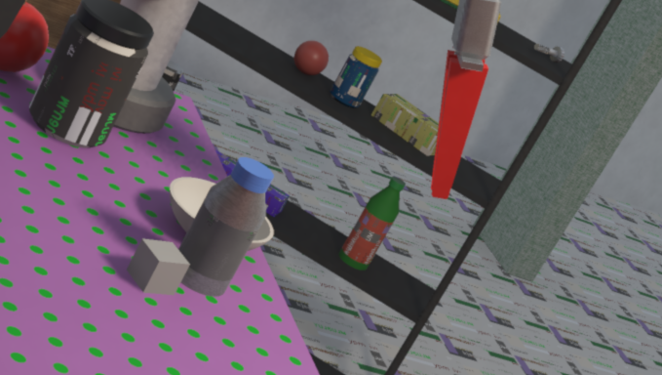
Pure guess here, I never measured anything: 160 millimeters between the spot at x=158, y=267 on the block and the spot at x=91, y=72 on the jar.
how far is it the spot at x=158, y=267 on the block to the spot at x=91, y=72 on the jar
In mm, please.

~222 millimeters.

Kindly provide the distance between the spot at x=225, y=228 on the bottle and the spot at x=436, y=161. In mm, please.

~215 millimeters.

